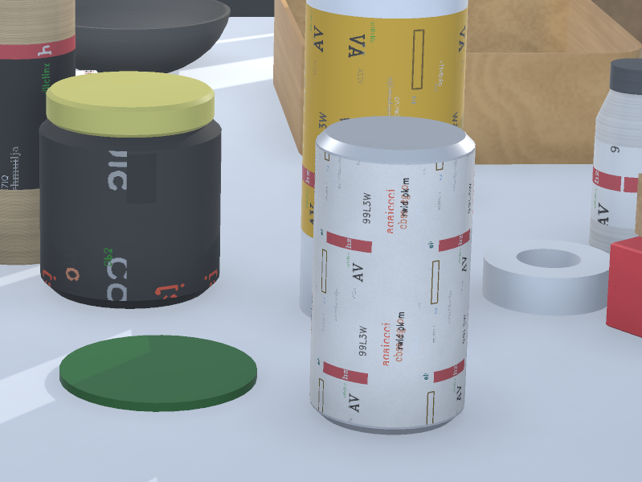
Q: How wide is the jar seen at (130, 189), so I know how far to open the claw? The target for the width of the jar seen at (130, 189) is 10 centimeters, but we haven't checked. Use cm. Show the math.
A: Distance from the camera ~ 110.2 cm
Edge pixels: (39, 190), (220, 190)
Size in pixels = 220 - 39 = 181 px
Focal length ~ 2270 px
Actual size = distance from the camera * size in pixels / focal length = 110.2 * 181 / 2270 = 8.8 cm
